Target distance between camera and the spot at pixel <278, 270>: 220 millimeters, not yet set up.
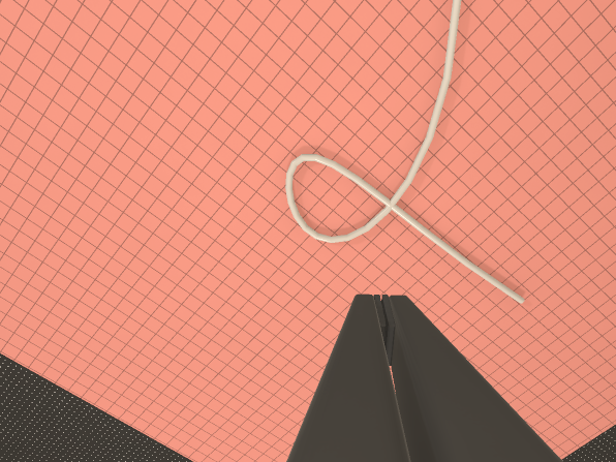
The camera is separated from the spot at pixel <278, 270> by 266 millimeters.
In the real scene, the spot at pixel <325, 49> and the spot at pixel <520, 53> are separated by 100 millimeters, point to point.
